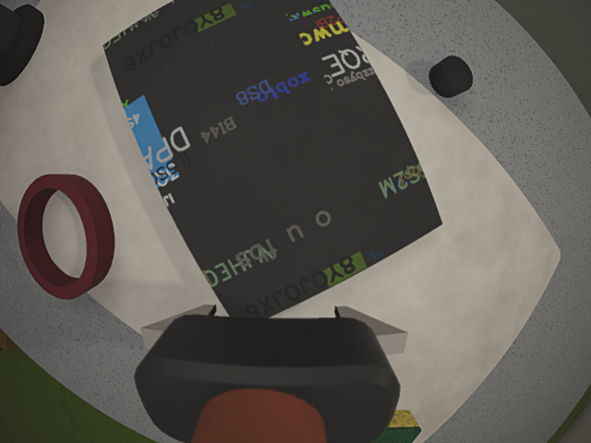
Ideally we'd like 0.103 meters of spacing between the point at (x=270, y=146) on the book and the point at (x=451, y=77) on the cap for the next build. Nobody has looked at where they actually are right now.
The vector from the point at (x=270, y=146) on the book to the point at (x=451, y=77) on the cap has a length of 0.14 meters.
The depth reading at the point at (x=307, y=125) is 0.153 meters.
